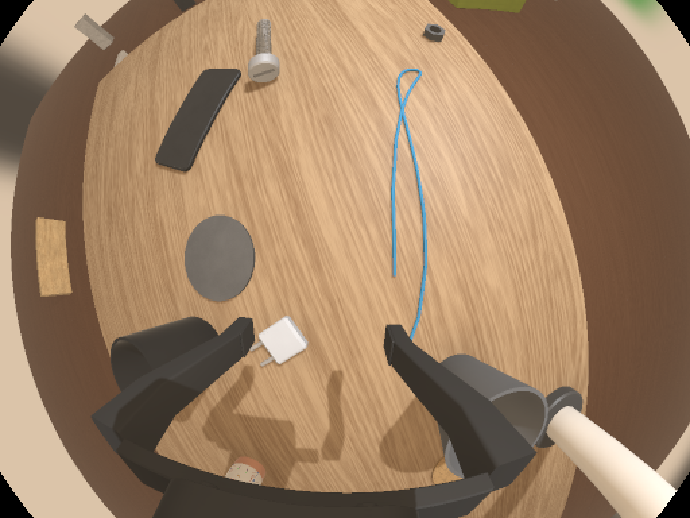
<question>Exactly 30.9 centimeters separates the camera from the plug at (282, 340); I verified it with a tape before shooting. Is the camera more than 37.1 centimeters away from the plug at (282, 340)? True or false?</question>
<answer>False</answer>
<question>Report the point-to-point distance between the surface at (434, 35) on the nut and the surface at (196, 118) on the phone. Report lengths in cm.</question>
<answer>~44.4 centimeters</answer>
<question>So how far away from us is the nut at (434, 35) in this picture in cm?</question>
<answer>~30.2 centimeters</answer>
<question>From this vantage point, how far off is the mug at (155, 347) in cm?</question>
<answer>~21.5 centimeters</answer>
